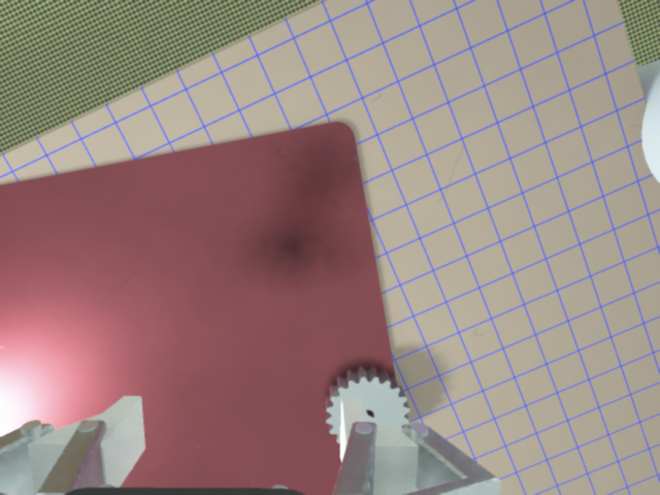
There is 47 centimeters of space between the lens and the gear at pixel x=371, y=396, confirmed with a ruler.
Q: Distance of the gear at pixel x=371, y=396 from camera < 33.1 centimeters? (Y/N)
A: N
